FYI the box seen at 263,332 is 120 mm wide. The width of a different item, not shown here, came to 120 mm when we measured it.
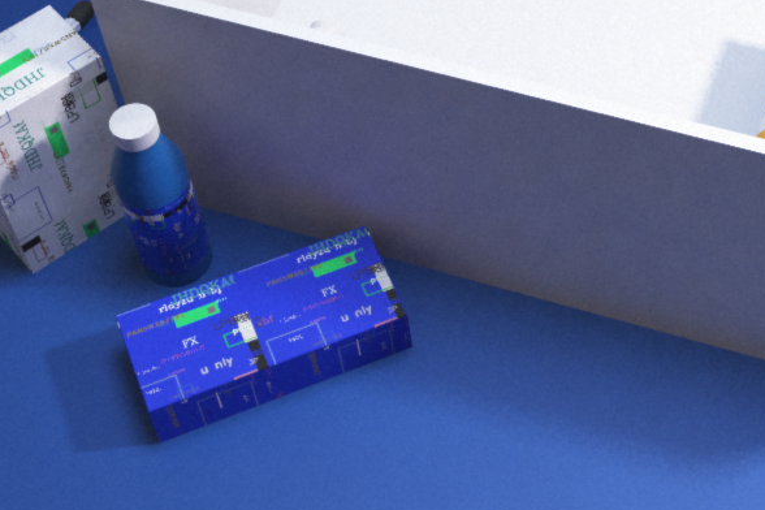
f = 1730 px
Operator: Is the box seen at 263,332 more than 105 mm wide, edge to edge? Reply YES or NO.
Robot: YES.
